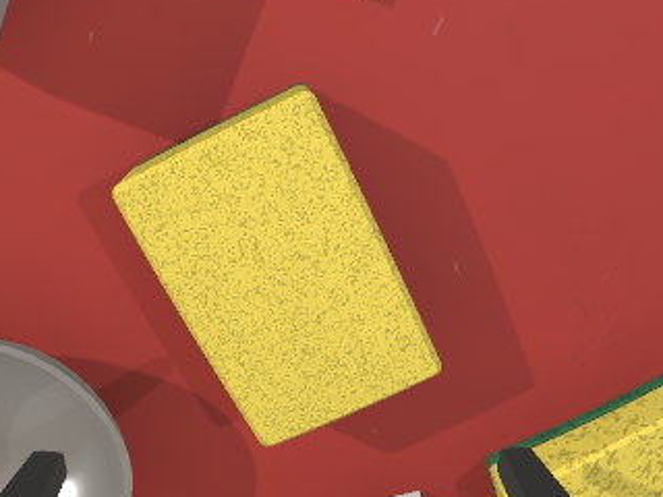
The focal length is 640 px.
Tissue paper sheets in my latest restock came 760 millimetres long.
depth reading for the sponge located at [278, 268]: 193 millimetres
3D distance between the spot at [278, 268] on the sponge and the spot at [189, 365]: 72 millimetres
